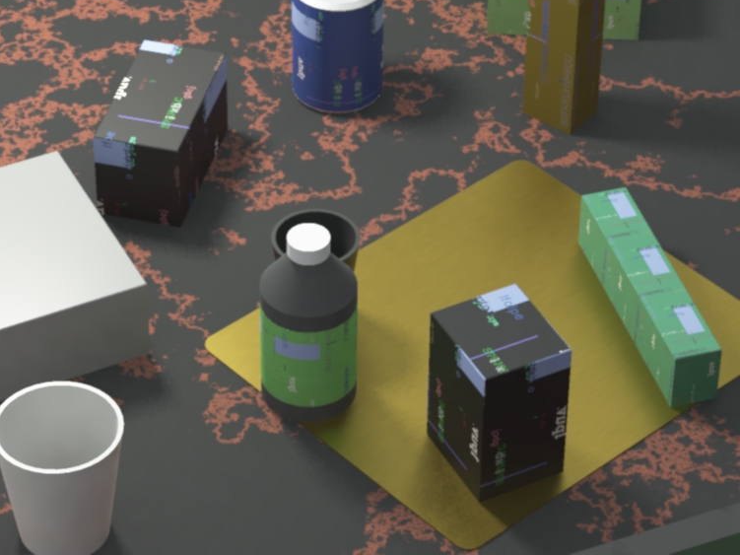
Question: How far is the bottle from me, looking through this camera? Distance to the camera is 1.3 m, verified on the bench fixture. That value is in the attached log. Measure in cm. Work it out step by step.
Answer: Depth = 130.0 cm (given)
No estimate is needed, so the answer is 130.0 cm.
